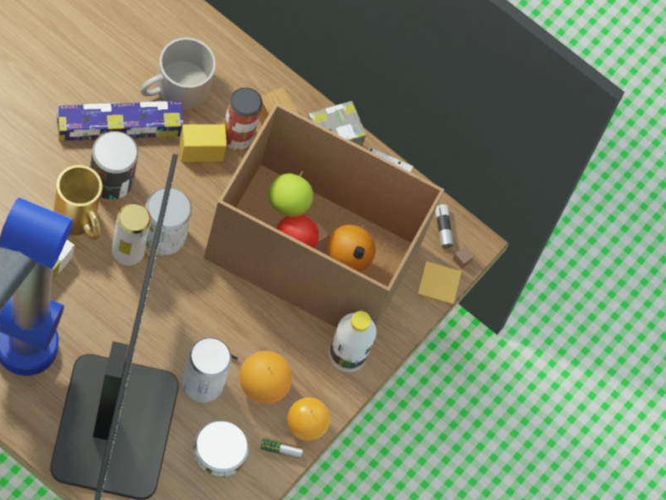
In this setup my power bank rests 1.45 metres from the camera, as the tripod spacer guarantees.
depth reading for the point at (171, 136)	4.81 metres.
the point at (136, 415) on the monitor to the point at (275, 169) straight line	0.49 metres.
